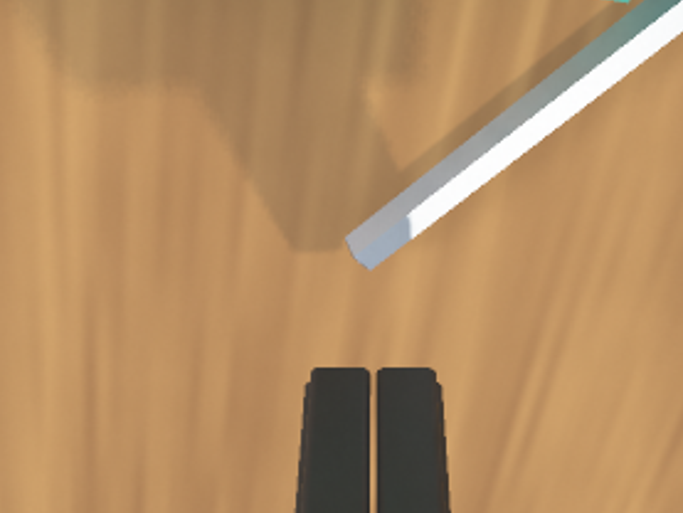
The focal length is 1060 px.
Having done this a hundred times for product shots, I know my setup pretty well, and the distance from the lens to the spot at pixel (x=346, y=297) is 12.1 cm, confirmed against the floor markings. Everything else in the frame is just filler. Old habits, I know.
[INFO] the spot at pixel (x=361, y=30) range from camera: 10.1 cm
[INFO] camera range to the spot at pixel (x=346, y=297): 12.1 cm
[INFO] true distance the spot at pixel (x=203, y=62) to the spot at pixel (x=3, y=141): 2.3 cm
